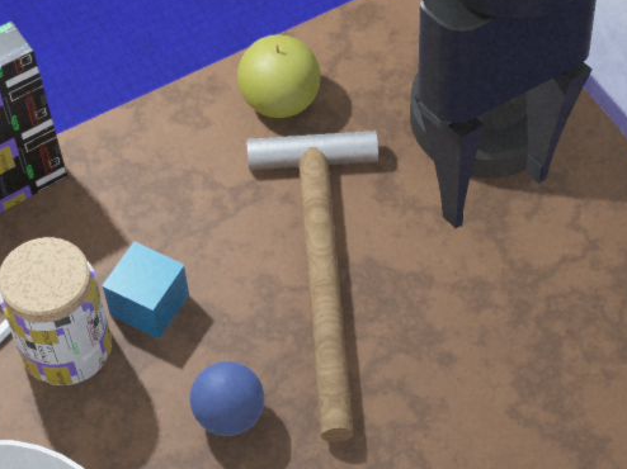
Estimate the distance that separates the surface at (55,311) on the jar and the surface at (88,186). About 218 mm
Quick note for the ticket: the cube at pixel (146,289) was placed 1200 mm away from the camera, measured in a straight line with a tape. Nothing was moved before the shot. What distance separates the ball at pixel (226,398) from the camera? About 1138 mm
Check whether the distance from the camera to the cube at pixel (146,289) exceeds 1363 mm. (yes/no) No
